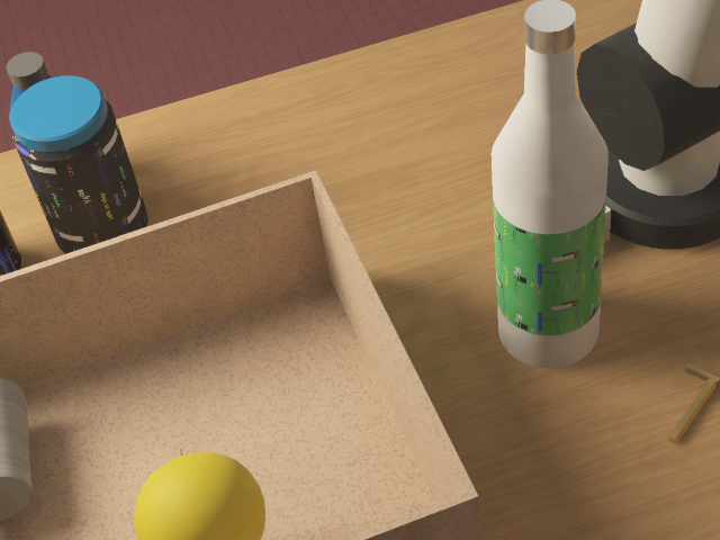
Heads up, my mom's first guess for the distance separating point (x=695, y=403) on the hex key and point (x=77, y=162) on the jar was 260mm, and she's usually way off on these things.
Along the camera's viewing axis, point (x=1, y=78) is 2248mm out.
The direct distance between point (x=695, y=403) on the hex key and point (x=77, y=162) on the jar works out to 494mm.
